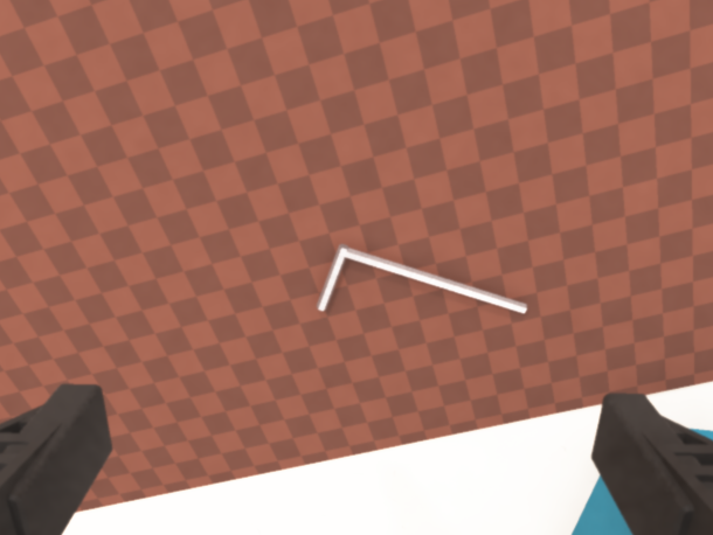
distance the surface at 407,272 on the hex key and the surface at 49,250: 0.127 m.
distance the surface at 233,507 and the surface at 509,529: 0.132 m.
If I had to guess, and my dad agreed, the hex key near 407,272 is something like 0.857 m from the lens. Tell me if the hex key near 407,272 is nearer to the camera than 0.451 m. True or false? True.
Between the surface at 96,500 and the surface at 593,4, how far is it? 0.282 m.
